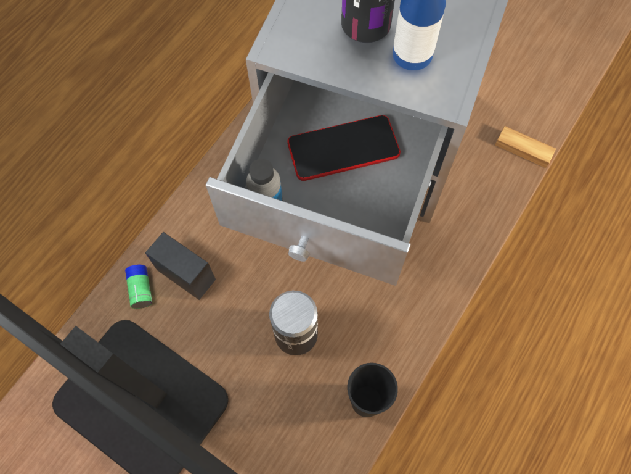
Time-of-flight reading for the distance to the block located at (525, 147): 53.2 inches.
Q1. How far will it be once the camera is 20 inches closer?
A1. That comes to 33.2 inches.

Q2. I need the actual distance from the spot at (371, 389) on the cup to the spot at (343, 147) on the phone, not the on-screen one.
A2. It comes to 17.4 inches.

